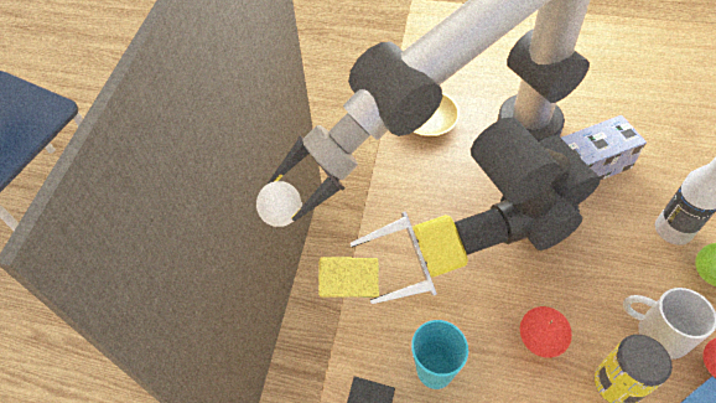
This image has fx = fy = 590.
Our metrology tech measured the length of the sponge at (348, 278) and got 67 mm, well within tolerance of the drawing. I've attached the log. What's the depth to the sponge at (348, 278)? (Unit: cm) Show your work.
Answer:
Physical size ~ 6.7 cm (as stated)
Opposite edges: (318, 277), (378, 277)
Apparent size = 378 - 318 = 60 px
Depth = focal length * physical size / apparent size = 590 * 6.7 / 60 = 65.9 cm
